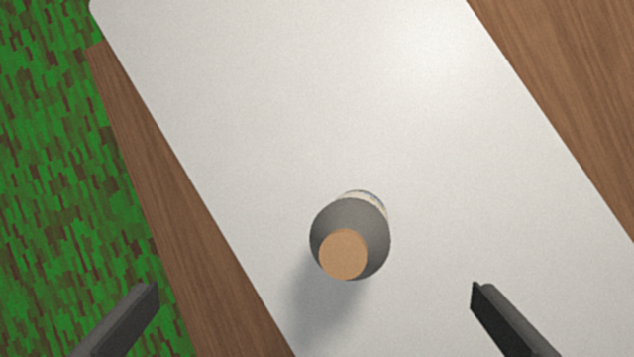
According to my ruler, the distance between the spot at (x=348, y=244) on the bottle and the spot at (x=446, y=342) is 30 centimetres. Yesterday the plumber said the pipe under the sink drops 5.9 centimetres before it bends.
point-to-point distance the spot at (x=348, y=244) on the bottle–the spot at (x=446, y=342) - 30 centimetres.
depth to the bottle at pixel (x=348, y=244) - 28 centimetres.
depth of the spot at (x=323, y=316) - 51 centimetres.
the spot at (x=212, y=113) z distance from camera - 53 centimetres.
